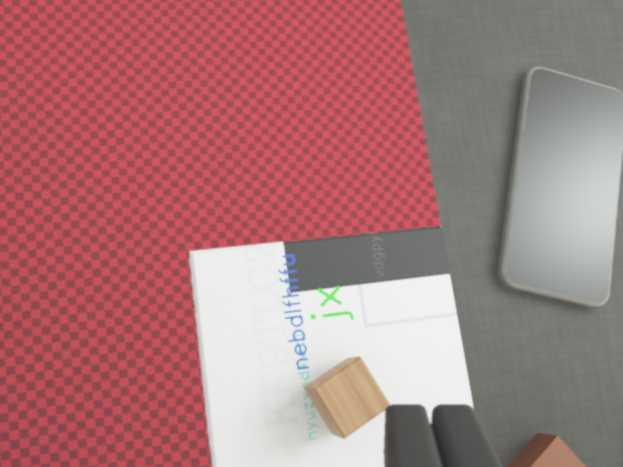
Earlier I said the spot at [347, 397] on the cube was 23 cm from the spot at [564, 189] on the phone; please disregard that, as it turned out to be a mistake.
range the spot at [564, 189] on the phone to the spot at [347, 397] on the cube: 20 cm
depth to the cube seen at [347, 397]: 35 cm
